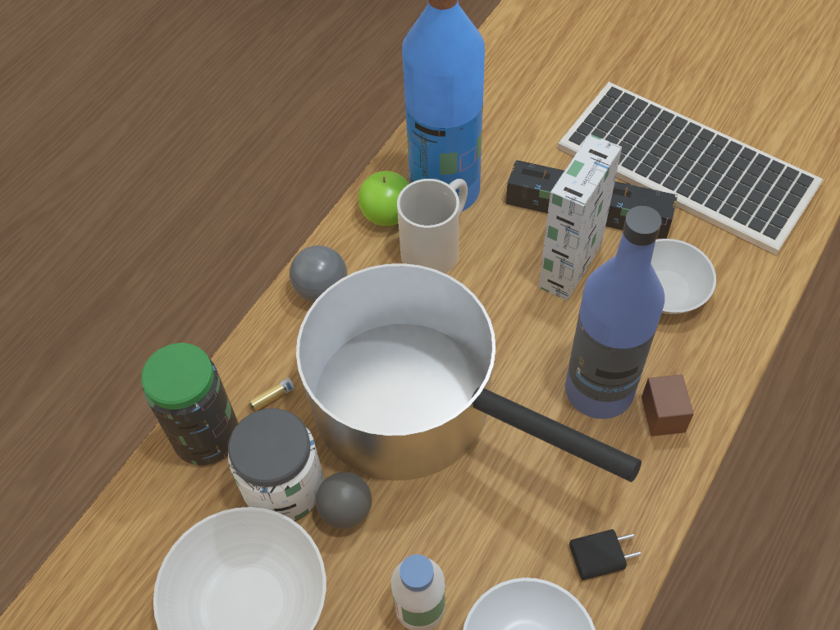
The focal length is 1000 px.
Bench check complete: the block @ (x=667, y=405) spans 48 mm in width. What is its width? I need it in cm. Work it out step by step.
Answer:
True span ≈ 4.8 cm, as given
So the width is 4.8 cm.
